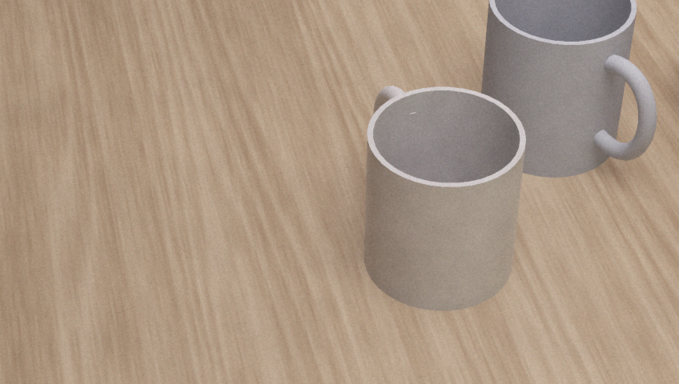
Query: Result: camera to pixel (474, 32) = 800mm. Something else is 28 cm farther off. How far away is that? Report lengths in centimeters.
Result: 108
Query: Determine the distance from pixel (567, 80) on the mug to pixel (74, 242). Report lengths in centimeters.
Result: 22.3
